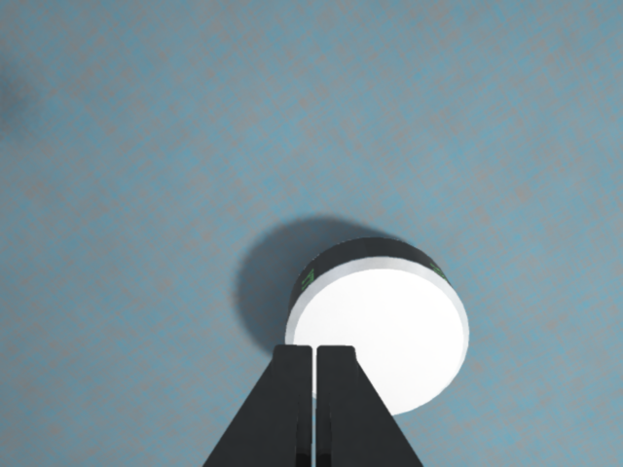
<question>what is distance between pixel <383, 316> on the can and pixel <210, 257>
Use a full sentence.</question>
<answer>In the real scene, pixel <383, 316> on the can and pixel <210, 257> are separated by 9 cm, point to point.</answer>
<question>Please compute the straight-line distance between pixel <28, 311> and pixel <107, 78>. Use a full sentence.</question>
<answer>As the crow flies, pixel <28, 311> to pixel <107, 78> is 13 cm.</answer>
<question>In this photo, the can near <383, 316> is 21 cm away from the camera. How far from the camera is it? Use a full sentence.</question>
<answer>The distance between the lens and the can near <383, 316> is 21 cm.</answer>
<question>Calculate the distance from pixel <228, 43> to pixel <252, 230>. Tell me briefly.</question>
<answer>Straight-line distance, pixel <228, 43> to pixel <252, 230>: 9 cm.</answer>
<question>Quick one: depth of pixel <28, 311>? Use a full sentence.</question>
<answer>The z-distance from the camera to pixel <28, 311> is 25 cm.</answer>
